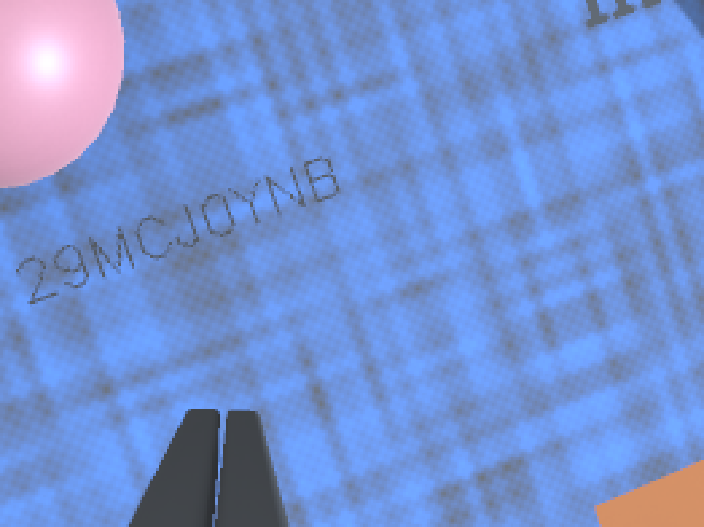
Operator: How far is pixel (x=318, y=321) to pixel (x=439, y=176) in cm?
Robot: ~3.4 centimetres
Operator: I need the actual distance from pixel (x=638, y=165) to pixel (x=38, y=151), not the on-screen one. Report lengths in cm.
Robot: ~11.1 centimetres
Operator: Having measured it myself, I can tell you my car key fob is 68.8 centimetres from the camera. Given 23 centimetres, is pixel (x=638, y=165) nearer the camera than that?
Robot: yes
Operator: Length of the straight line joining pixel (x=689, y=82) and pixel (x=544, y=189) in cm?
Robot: ~3.6 centimetres
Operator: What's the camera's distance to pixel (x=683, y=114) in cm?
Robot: ~18.5 centimetres
